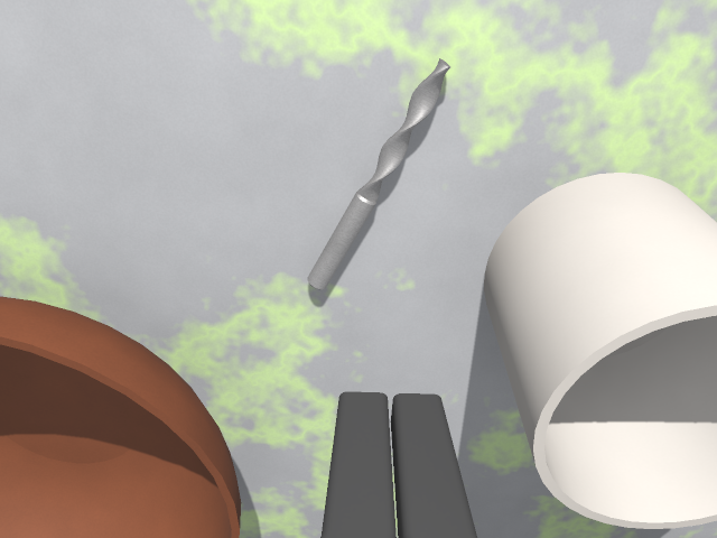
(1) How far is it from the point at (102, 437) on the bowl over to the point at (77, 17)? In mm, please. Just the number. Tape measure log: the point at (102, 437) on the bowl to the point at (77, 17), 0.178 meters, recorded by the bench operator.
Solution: 178
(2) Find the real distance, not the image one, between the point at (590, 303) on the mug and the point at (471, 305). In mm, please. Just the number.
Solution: 78
